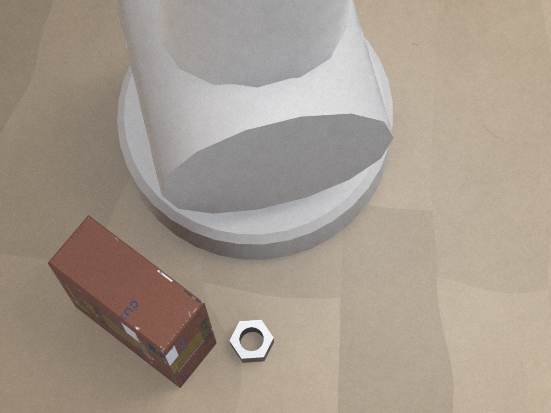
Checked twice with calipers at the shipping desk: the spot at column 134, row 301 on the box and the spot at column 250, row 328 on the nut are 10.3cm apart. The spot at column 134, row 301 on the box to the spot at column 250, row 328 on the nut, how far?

10.3cm

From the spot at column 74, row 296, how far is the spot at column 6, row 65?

17.8cm

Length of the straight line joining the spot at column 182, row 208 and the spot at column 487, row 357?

20.5cm

